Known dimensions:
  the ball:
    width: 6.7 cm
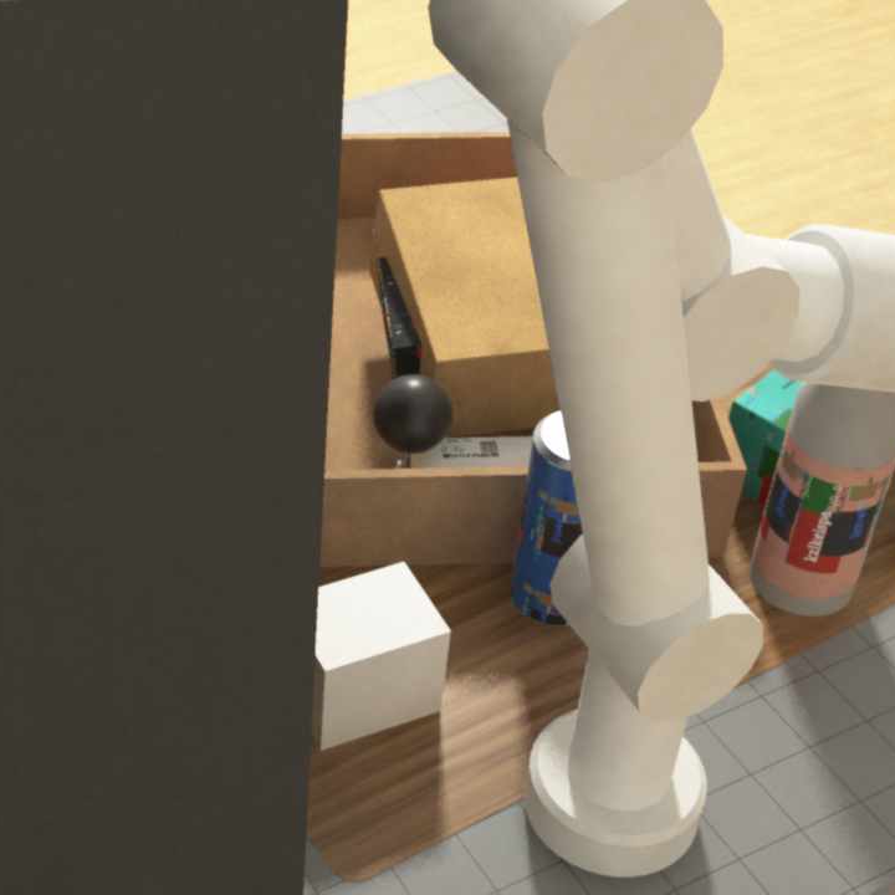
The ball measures 6.7 cm across.
